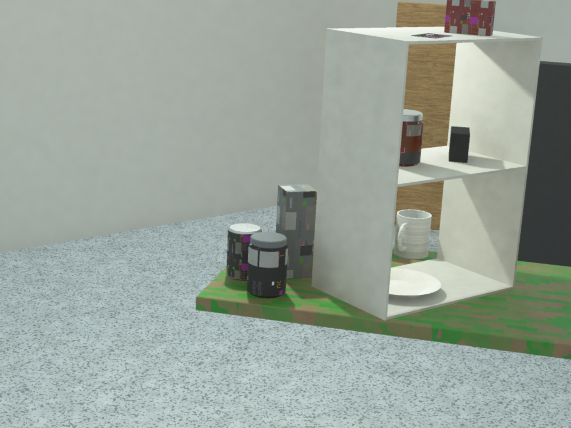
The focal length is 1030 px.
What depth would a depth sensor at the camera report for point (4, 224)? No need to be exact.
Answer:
~4.4 m
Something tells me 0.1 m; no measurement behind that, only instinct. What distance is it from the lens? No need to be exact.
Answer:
~4.4 m
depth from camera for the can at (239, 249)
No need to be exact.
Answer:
~2.2 m
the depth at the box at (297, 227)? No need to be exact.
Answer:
~2.2 m
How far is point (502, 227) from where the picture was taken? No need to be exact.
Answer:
~2.3 m
